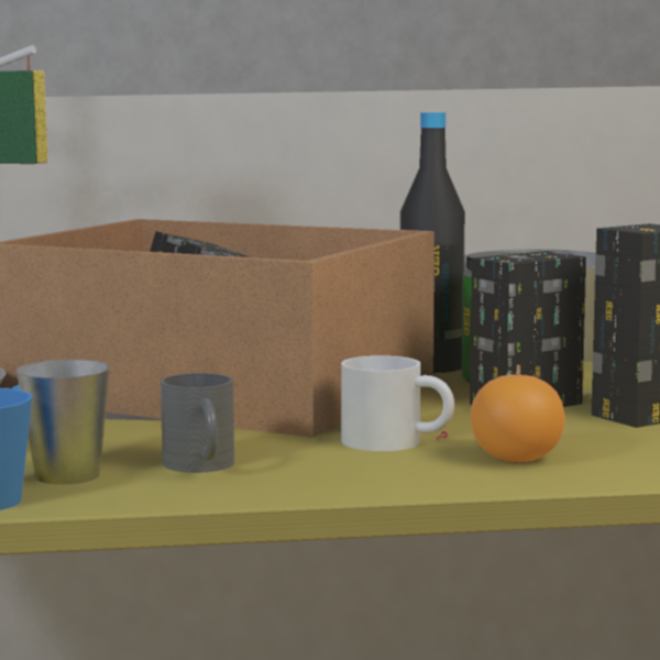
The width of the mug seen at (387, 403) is 0.1 meters.
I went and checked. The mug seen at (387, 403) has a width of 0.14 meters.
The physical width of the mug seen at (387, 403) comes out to 0.14 meters.
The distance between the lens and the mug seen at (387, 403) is 1.82 meters.
